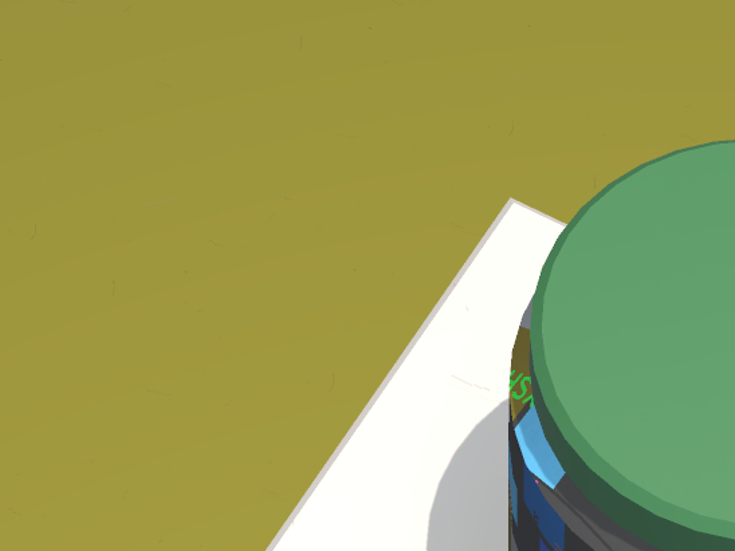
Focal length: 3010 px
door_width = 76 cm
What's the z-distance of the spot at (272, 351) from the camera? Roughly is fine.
148 cm or so.
